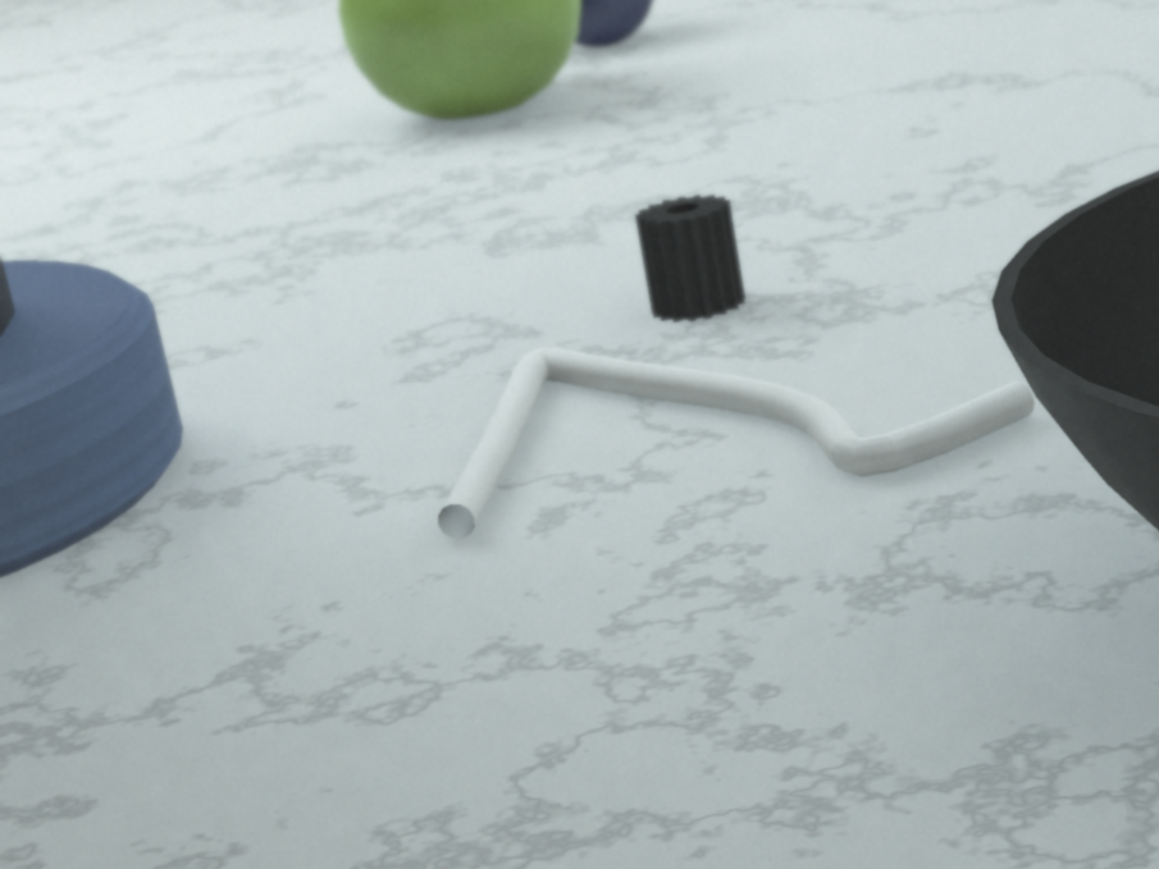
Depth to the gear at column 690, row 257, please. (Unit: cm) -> 59.7 cm
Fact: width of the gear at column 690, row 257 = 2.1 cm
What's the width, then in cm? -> 2.1 cm
